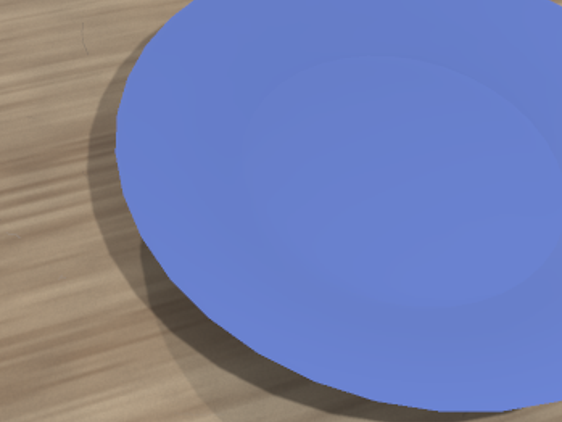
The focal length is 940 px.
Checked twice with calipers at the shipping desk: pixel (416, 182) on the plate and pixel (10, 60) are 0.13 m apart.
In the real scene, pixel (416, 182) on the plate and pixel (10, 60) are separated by 0.13 m, point to point.
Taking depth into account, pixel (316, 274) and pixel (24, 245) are 0.078 m apart.
